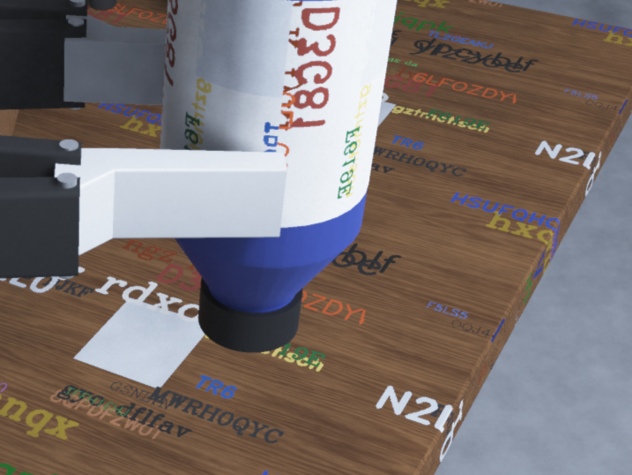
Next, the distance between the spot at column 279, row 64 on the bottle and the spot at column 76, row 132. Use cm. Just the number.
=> 73.1
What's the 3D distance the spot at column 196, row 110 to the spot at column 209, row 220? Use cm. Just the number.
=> 2.8
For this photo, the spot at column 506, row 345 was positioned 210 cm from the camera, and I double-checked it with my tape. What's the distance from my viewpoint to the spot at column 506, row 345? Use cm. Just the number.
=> 210
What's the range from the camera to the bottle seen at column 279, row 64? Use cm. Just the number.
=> 31
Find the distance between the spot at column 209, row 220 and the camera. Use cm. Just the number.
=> 32.2
